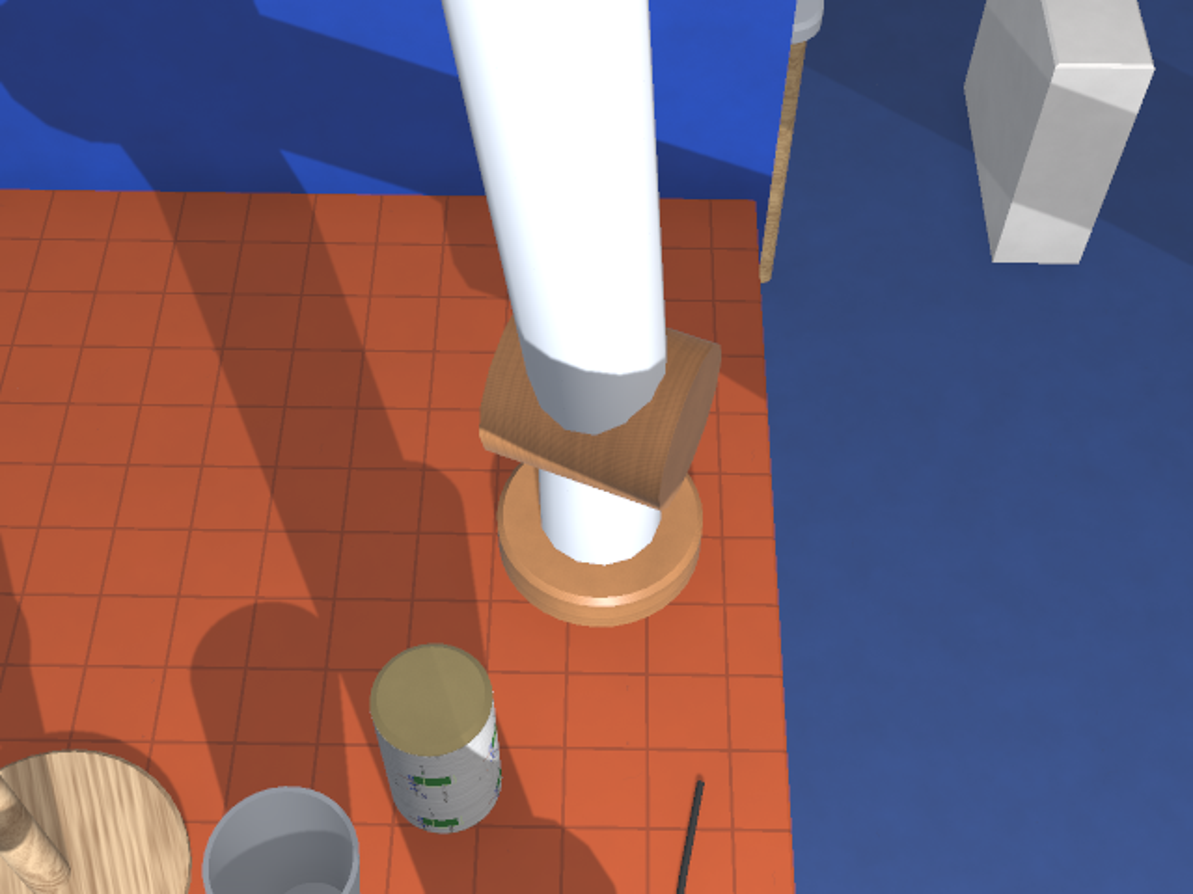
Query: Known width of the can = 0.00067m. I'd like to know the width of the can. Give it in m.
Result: I think there's been a mix-up: it looks like 0.061m, not 0.00067m.
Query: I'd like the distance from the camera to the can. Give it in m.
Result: 0.846m
